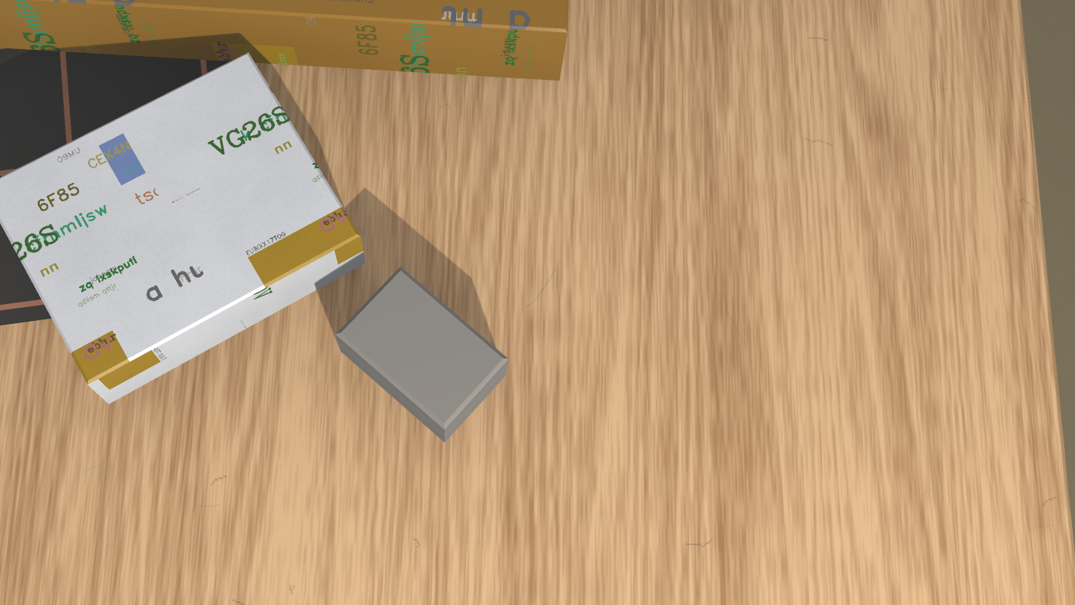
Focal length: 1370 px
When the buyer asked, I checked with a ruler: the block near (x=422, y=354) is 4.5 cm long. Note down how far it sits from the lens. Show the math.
Real size ≈ 4.5 cm (from the question)
Edge pixels: (365, 303), (479, 403)
Size in the image = √((479 − 365)² + (403 − 303)²) = 152 px
Depth = focal length × real size / size in the image = 1370 × 4.5 / 152 = 40.6 cm
